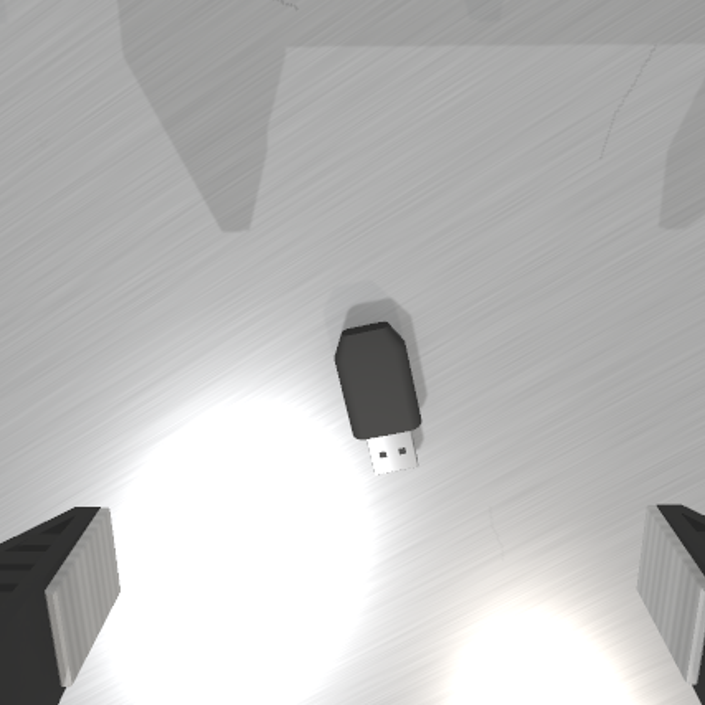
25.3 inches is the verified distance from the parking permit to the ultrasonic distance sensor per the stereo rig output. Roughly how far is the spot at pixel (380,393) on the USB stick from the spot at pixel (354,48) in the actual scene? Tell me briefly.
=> Straight line: 3.3 inches.
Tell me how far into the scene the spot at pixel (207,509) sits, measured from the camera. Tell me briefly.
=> The spot at pixel (207,509) sits about 8.1 inches away.
